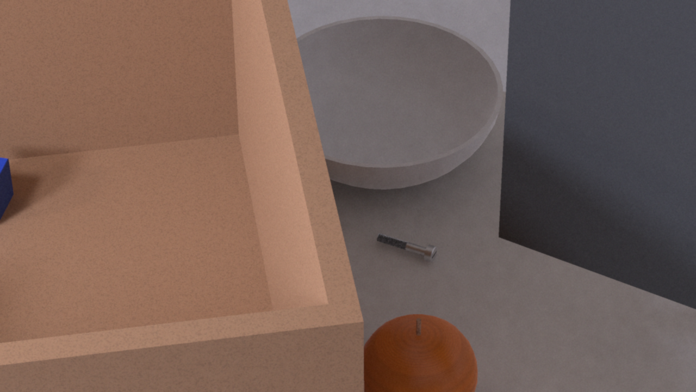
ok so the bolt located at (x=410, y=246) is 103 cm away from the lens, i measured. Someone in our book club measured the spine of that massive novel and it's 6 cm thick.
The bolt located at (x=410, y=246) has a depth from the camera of 103 cm.
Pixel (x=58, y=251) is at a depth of 103 cm.
